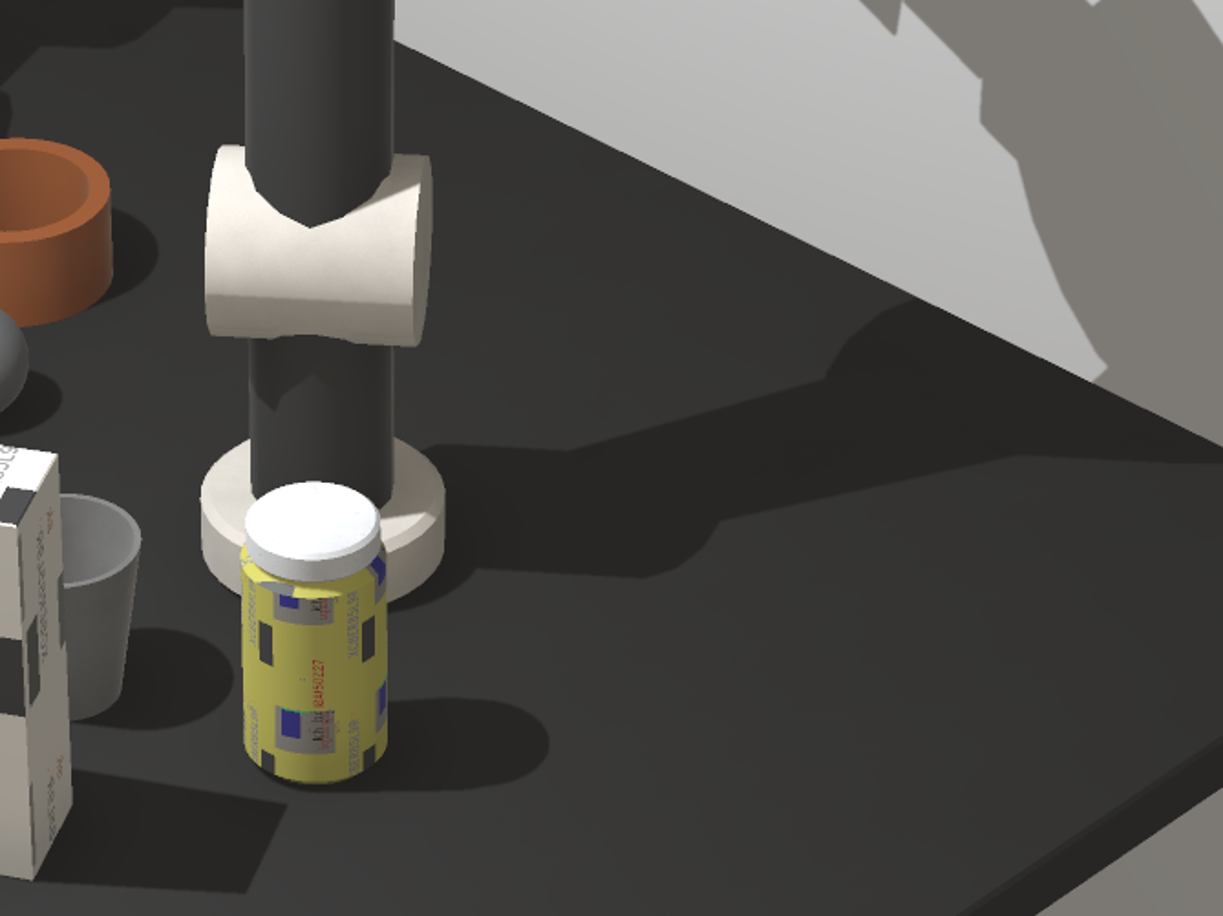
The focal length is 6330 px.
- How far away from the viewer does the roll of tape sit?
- ~311 centimeters
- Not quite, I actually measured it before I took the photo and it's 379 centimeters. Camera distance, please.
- 379 centimeters
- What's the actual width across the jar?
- ~7 centimeters
